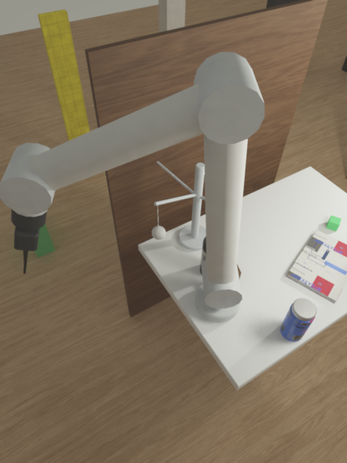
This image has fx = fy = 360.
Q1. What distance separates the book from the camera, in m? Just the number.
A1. 1.125

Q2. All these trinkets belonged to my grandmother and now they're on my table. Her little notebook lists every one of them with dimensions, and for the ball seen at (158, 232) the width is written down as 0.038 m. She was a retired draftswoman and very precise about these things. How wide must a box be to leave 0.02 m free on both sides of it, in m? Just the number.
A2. 0.078

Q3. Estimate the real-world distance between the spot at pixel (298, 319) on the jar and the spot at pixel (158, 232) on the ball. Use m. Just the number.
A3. 0.427

